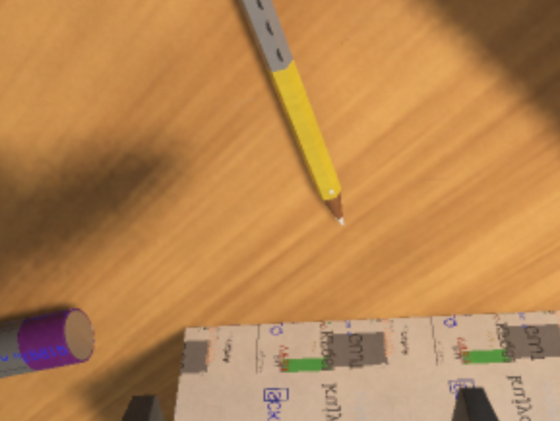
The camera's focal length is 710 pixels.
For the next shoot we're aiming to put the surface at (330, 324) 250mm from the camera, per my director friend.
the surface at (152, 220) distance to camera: 243mm.
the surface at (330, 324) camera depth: 281mm.
